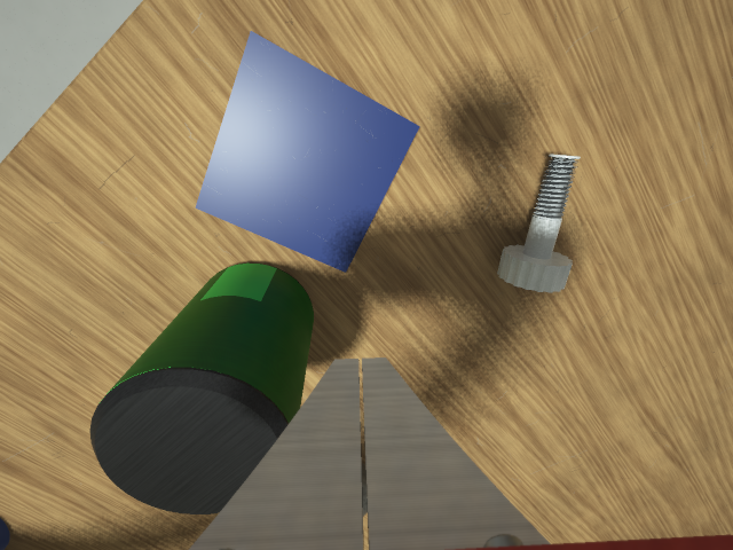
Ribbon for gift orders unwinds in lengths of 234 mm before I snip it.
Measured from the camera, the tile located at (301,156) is 189 mm away.
